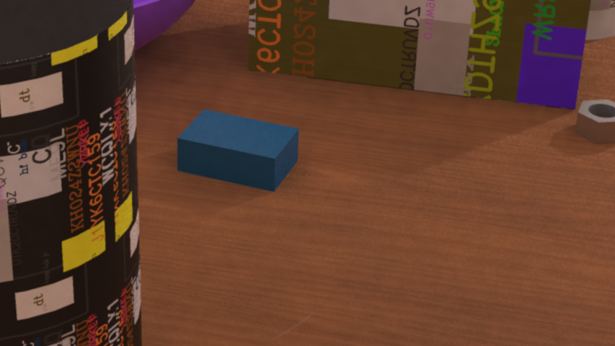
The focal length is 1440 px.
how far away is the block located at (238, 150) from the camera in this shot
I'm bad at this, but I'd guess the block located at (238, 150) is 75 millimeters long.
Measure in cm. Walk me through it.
Actual span ≈ 4.7 cm
Edges: (178, 137), (295, 162)
Span in the image = √((295 - 178)² + (162 - 137)²) = 120 px
Depth = focal length × actual span / span in the image = 1440 × 4.7 / 120 = 56.4 cm
